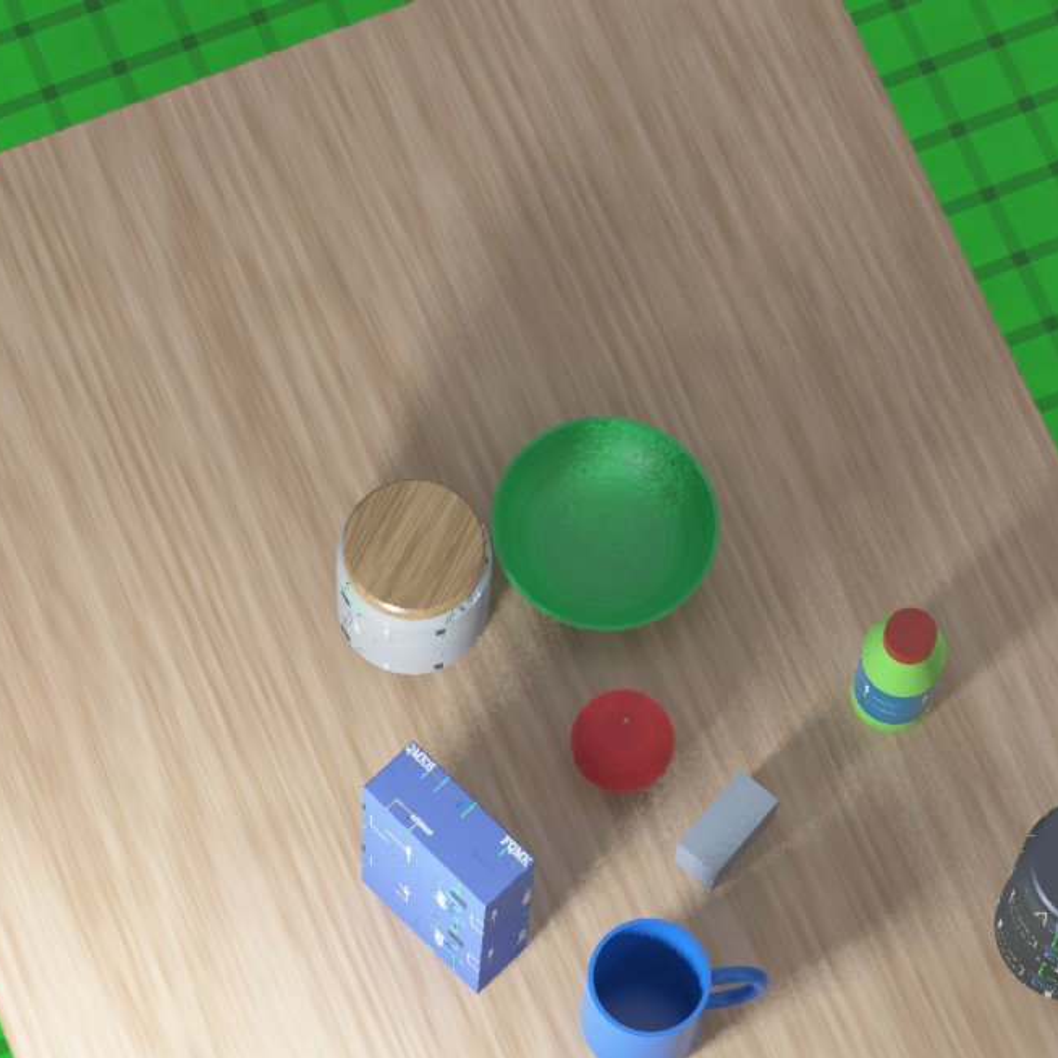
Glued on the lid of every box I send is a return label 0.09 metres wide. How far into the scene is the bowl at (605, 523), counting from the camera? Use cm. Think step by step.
Actual size ≈ 13.5 cm
Opposite edges: (490, 523), (719, 523)
Apparent size = 719 − 490 = 229 px
Focal length ≈ 5020 px
Distance = focal length × actual size ÷ apparent size = 5020 × 13.5 ÷ 229 = 295.9 cm
